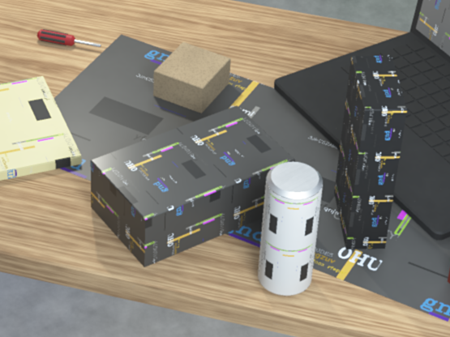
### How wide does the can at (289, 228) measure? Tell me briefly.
0.05 m, roughly.

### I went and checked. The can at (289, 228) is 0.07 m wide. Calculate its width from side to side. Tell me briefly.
0.07 m

